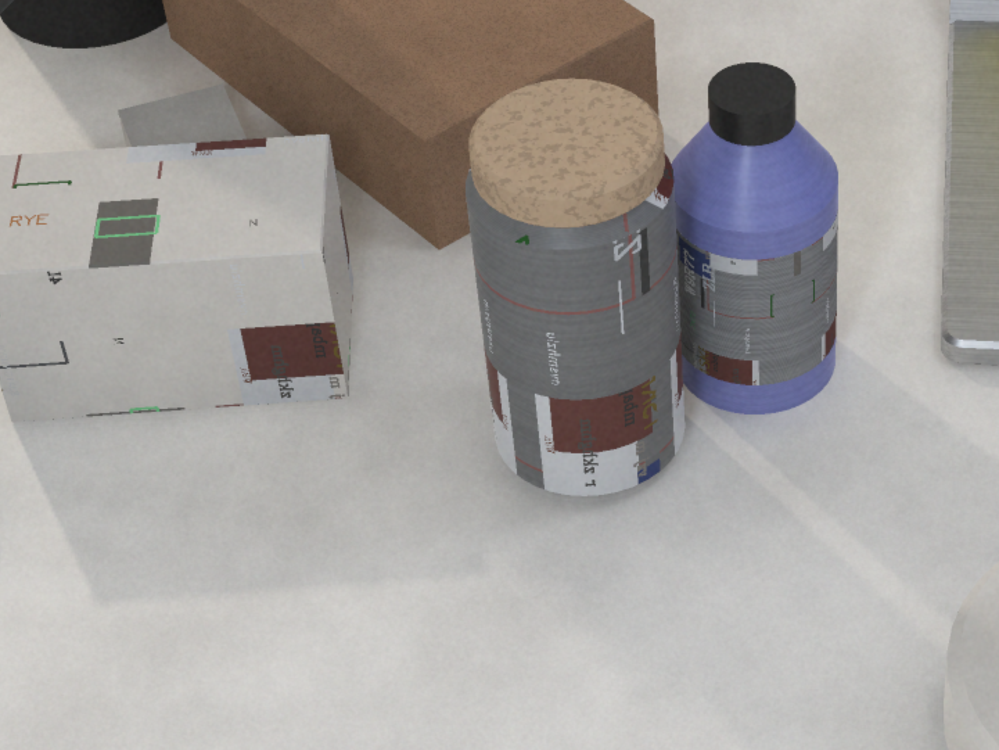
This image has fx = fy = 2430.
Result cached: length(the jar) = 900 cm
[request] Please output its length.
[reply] That 900 cm doesn't fit this picture. I'd estimate 14.8 cm.
